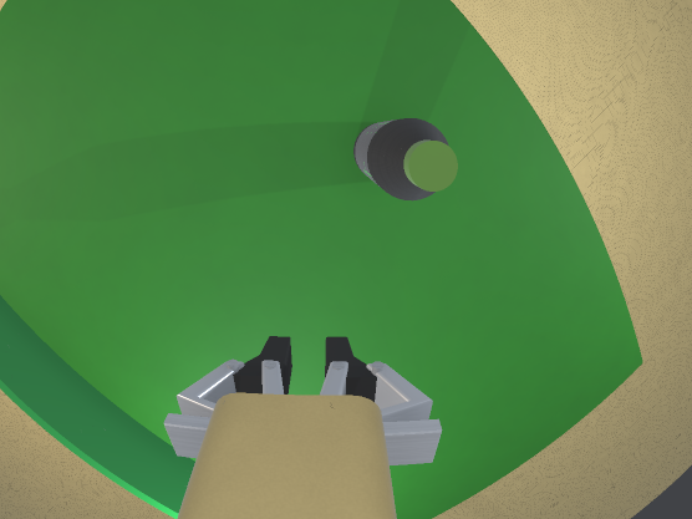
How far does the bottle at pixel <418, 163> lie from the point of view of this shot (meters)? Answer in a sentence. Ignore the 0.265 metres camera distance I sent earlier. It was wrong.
The depth is 0.201 metres.
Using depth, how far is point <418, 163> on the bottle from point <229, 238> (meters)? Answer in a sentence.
It's about 0.242 metres.
